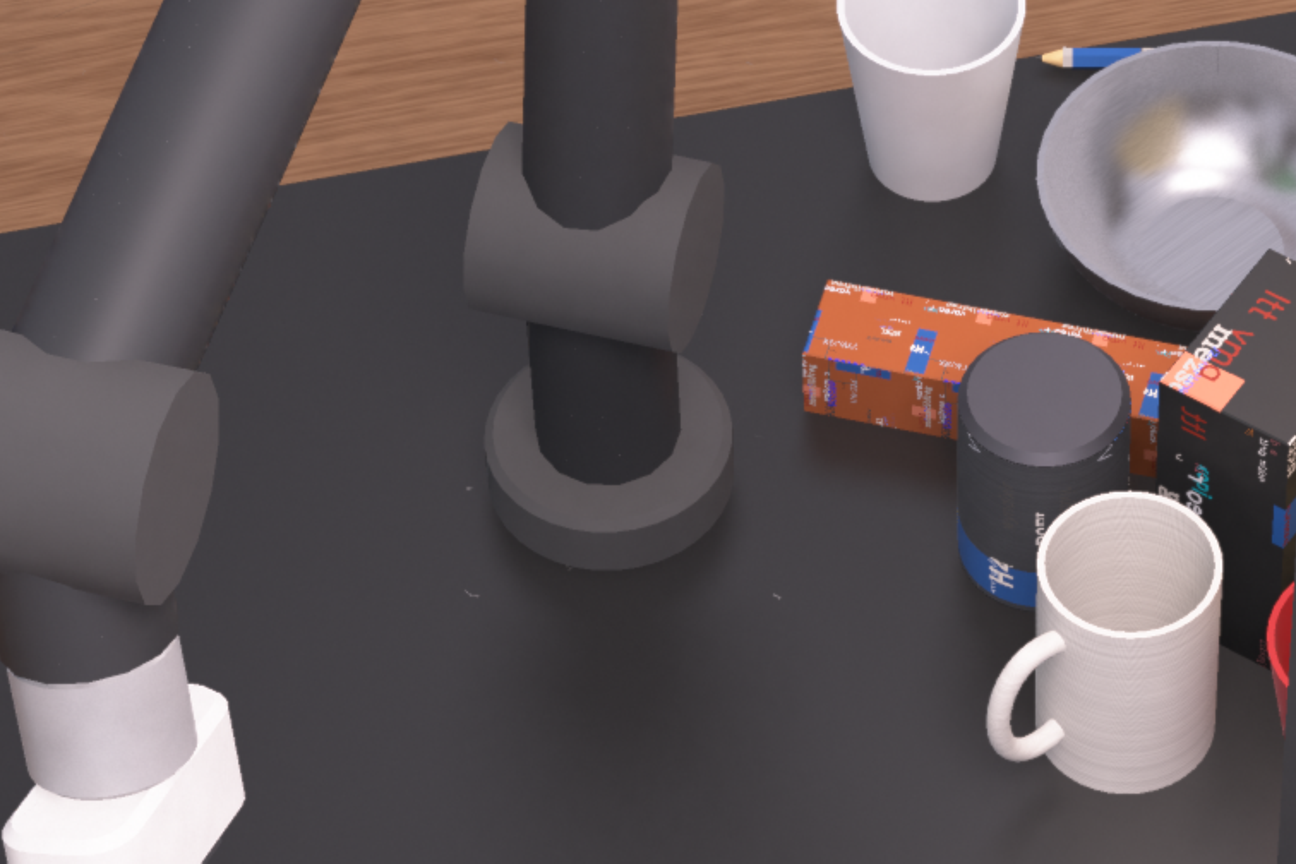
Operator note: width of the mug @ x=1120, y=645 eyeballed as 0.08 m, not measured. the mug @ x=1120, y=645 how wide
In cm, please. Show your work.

Distance ≈ 272.5 cm
Edge pixels: (1038, 612), (1215, 671)
Size in pixels = sqrt((1215 - 1038)^2 + (671 - 612)^2) = 187 px
Focal length ≈ 6530 px
Physical size = distance * size in pixels / focal length = 272.5 * 187 / 6530 = 7.8 cm
